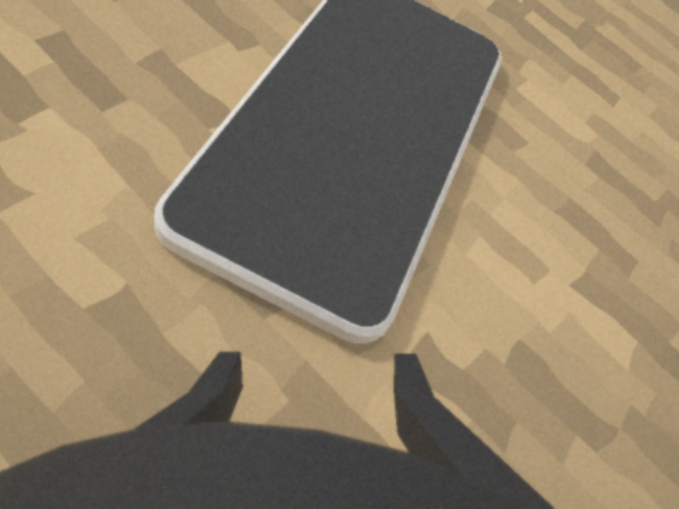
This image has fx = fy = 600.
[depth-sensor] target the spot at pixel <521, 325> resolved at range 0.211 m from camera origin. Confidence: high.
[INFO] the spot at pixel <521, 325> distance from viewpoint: 0.211 m
